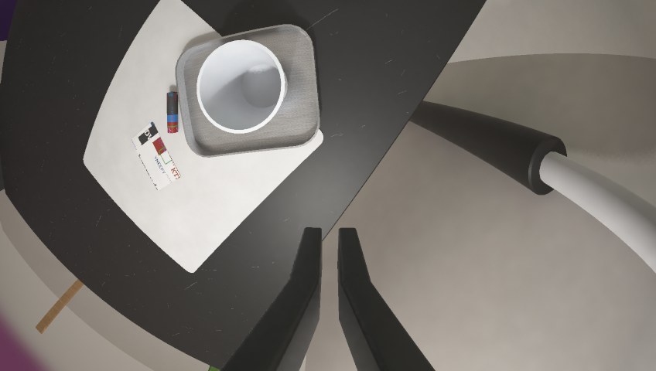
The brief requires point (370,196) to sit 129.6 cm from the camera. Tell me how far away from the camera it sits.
Approx. 100.1 cm

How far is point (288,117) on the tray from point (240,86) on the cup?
Approx. 6.4 cm

